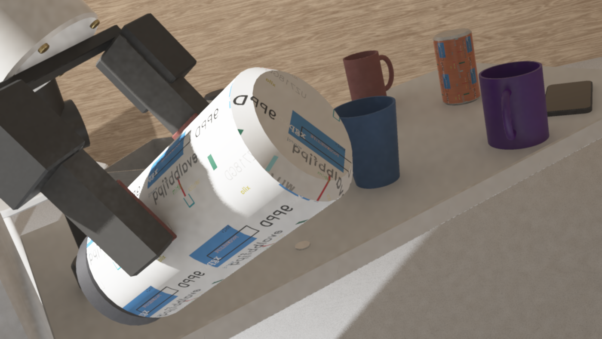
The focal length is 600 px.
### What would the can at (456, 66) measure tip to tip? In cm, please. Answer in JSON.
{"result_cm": 12.9}

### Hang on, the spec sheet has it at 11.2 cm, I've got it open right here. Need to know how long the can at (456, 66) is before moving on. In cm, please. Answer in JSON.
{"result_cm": 11.2}

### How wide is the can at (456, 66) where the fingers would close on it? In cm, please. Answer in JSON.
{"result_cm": 5.6}

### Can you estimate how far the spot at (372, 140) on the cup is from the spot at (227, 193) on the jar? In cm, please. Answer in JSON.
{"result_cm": 48.3}

